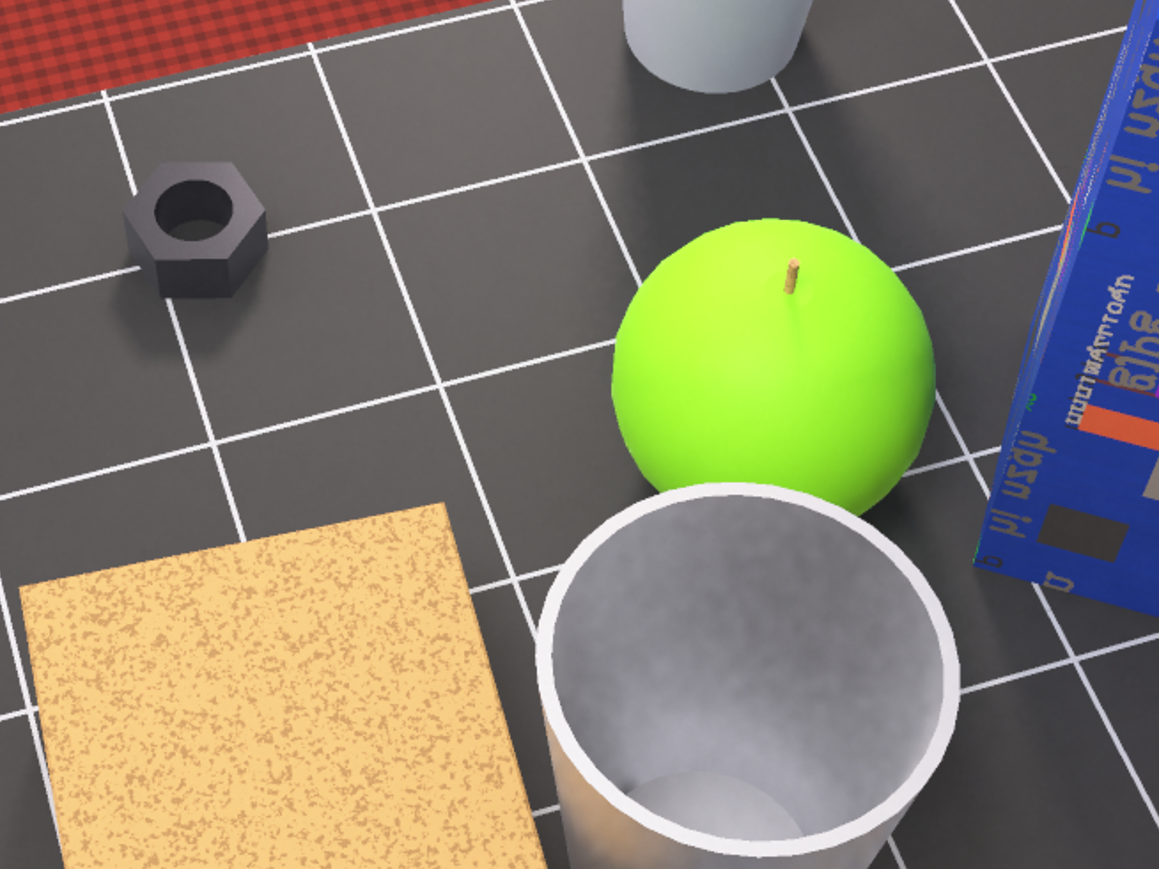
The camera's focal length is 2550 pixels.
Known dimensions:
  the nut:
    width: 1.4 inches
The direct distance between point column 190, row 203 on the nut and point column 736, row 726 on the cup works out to 8.1 inches.
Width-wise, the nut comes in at 1.4 inches.
